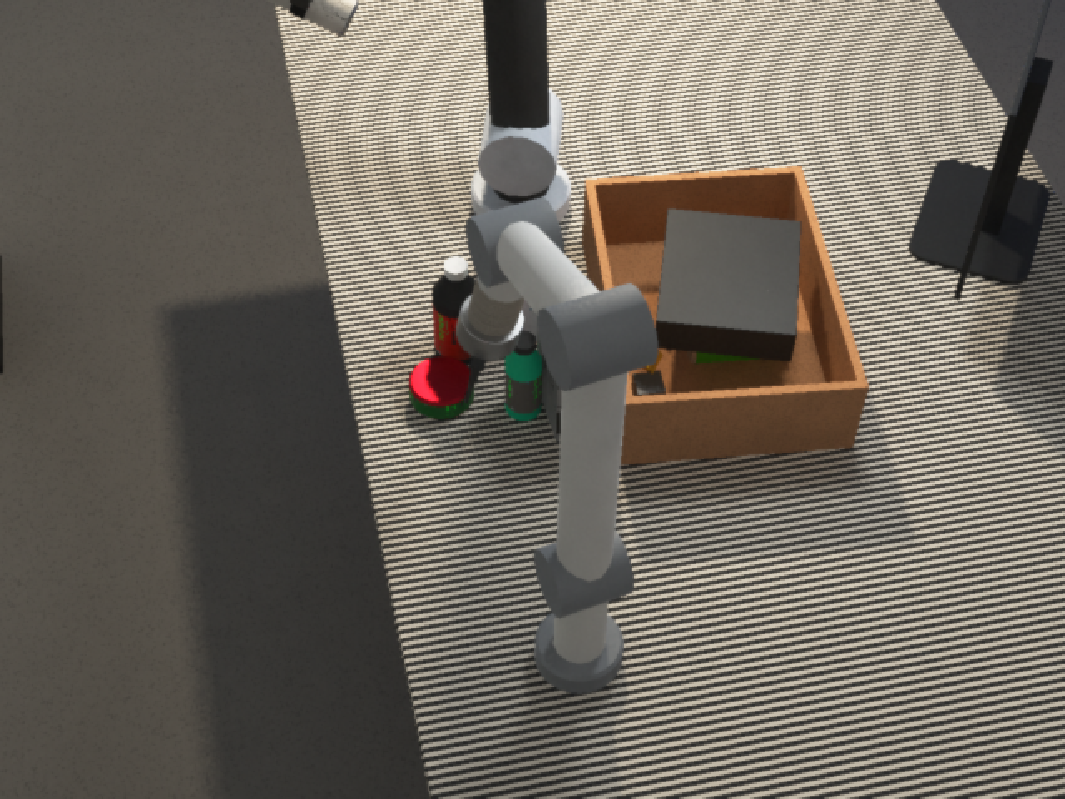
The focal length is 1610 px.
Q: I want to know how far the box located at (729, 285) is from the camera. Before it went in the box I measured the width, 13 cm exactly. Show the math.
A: True span ≈ 13.0 cm (given)
Opposite edges: (662, 278), (797, 291)
Apparent span = √((797 − 662)² + (291 − 278)²) = 136 px
Distance = focal length × true span ÷ apparent span = 1610 × 13.0 ÷ 136 = 153.9 cm
